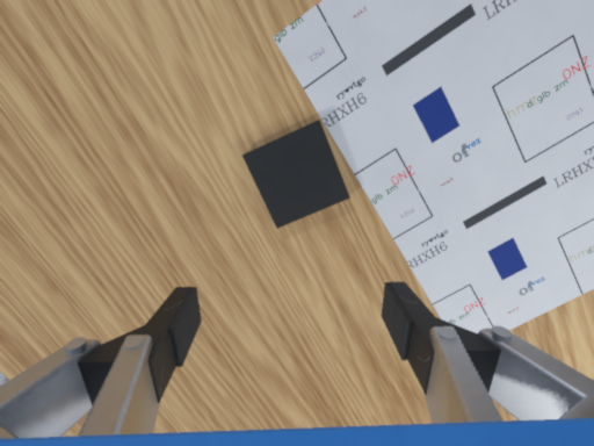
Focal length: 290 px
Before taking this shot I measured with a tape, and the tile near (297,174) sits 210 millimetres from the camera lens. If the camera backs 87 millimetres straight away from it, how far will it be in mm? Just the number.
297
